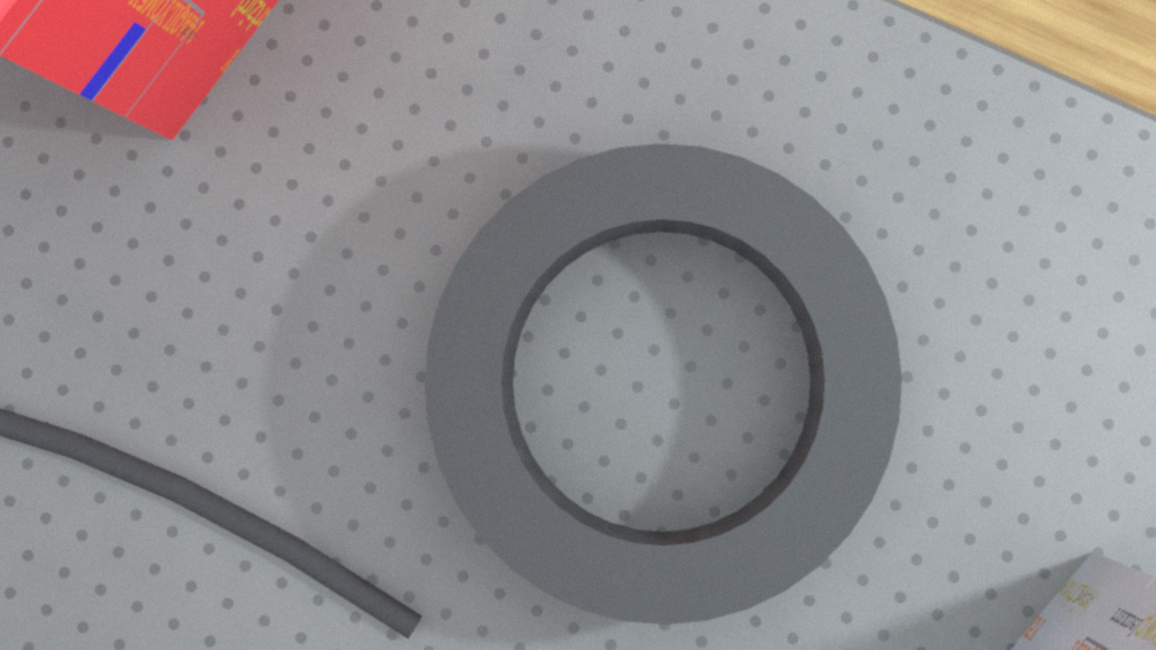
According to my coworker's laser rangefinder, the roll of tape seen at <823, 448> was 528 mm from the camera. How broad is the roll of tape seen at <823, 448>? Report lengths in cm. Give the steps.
Depth = 52.8 cm (your figure)
Endpoints: (494, 552), (831, 216)
Span in pixels = √((831 - 494)² + (552 - 216)²) = 476 px
Focal length ≈ 2250 px
Actual span = depth · span in pixels / focal length = 52.8 · 476 / 2250 = 11.2 cm
